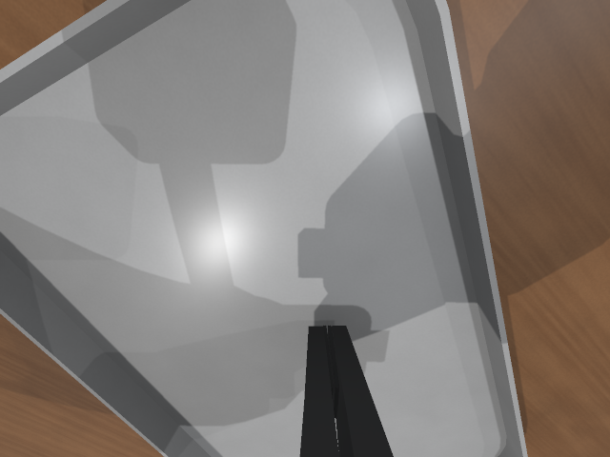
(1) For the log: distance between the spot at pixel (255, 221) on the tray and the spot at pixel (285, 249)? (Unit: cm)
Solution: Just about 1.6 cm.
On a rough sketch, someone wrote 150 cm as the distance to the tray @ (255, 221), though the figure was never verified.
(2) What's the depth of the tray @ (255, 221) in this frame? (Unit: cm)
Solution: Its depth is about 9.9 cm.
